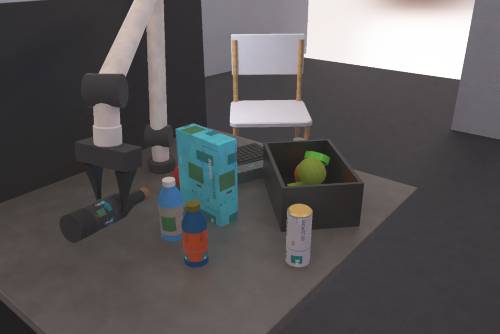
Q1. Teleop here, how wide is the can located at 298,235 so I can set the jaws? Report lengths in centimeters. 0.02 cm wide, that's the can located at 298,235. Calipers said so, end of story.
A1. I think there's been a mix-up: it looks like 5 cm, not 0.02 cm.

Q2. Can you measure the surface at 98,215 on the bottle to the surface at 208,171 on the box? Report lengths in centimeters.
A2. 28.4 cm

